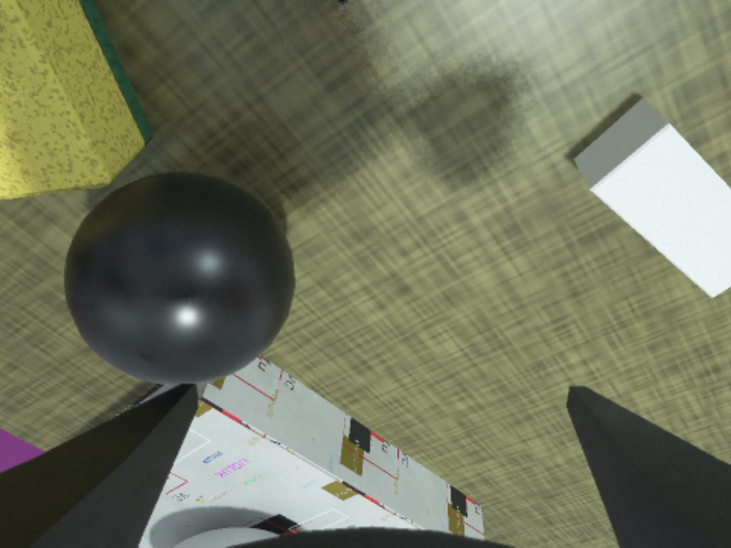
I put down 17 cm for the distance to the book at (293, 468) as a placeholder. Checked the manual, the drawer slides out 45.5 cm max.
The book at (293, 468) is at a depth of 23.2 cm.
